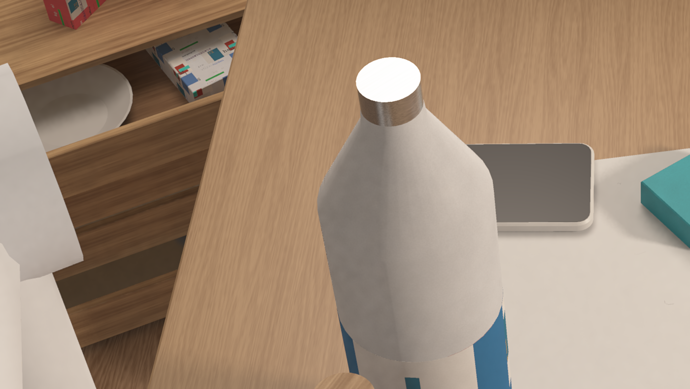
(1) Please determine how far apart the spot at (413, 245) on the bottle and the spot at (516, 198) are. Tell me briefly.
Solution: Close to 33.9 centimetres.
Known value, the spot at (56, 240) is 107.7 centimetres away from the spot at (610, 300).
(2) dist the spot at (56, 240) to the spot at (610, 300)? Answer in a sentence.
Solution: You said it's 107.7 centimetres.
